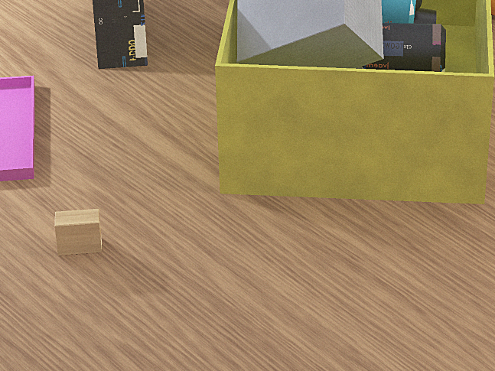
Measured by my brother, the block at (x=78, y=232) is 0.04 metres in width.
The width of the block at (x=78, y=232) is 0.04 metres.
